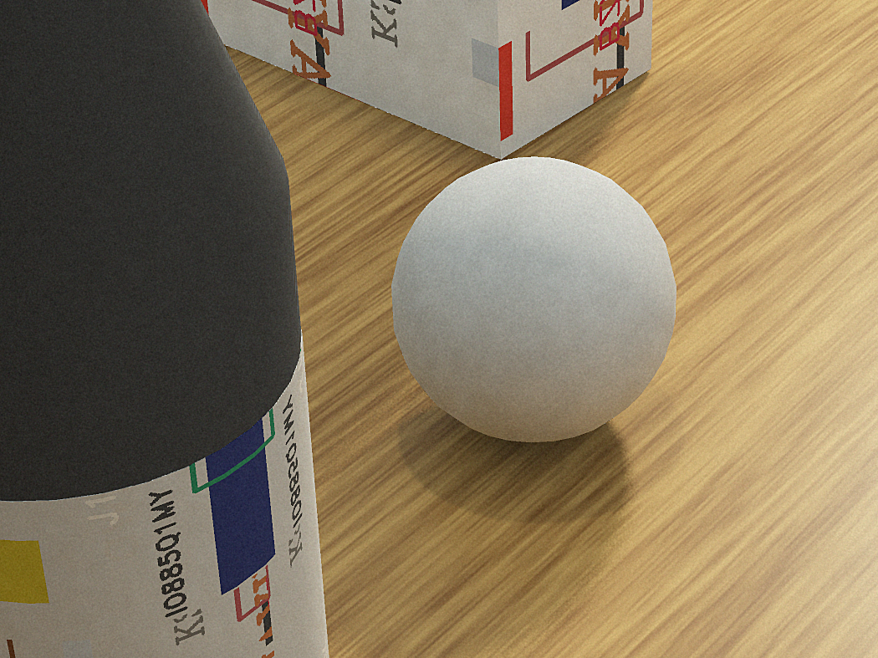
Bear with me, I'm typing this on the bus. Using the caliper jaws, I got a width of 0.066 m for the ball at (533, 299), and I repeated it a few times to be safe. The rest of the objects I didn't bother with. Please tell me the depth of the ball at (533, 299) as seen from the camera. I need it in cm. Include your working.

Actual span: about 6.6 cm (from the question)
Edge pixels: (392, 299), (676, 299)
Span in pixels = 676 - 392 = 284 px
Focal length: about 2240 px
Depth = focal length * actual span / span in pixels = 2240 * 6.6 / 284 = 52.1 cm
